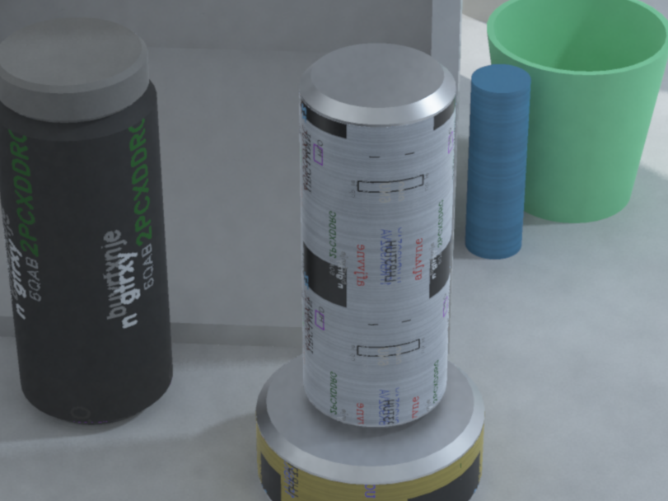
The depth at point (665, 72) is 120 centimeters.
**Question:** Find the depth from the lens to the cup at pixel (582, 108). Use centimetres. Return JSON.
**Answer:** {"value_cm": 101.6}

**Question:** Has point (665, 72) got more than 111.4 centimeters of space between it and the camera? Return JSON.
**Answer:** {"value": true}

